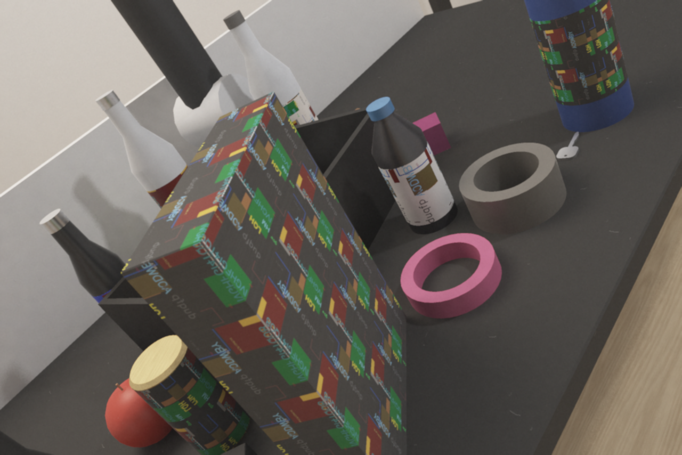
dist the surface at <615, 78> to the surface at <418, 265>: 33.2 cm
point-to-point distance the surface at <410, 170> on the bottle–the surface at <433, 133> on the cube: 20.6 cm
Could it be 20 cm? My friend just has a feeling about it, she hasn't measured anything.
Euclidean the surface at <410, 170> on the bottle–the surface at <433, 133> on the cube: 20.6 cm
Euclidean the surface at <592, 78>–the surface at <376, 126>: 26.6 cm
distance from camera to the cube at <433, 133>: 83.8 cm
